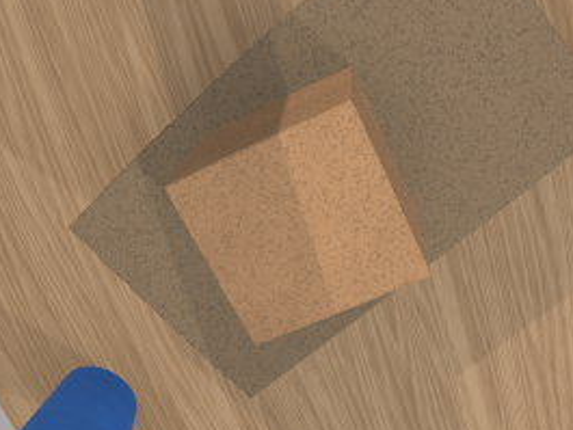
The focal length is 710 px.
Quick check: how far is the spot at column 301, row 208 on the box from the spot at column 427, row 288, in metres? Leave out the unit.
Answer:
0.202
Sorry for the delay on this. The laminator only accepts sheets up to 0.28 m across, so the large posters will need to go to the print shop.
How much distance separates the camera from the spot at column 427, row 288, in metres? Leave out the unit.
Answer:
0.412
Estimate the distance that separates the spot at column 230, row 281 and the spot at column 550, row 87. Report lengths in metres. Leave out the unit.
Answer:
0.153
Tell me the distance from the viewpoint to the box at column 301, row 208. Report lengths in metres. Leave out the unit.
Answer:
0.231
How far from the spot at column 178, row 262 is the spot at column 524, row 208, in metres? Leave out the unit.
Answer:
0.199
